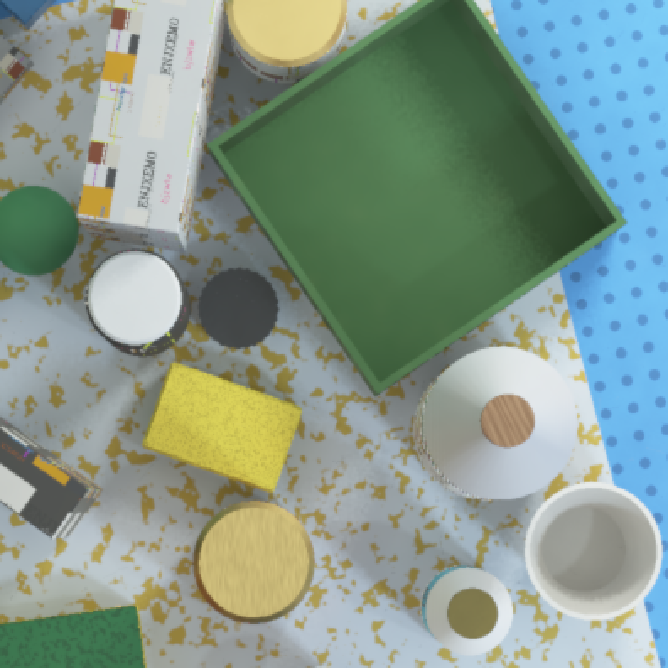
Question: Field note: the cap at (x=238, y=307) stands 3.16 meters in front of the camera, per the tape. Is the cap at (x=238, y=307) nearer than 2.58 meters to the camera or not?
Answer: No.

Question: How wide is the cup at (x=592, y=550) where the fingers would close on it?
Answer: 0.1 meters.

